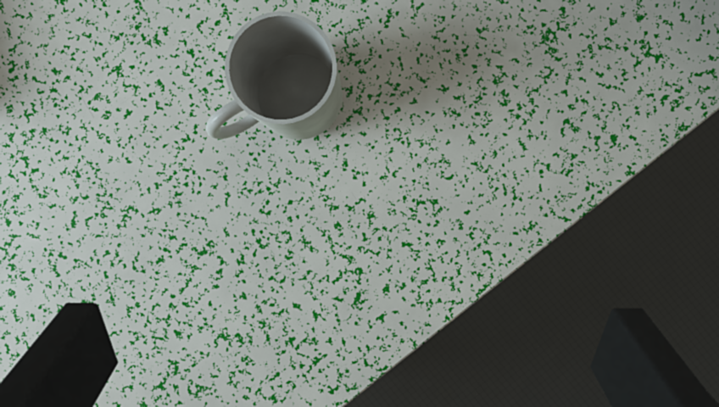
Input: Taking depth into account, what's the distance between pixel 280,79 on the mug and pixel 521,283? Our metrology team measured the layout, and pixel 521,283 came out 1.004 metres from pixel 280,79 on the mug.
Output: 1.004 metres
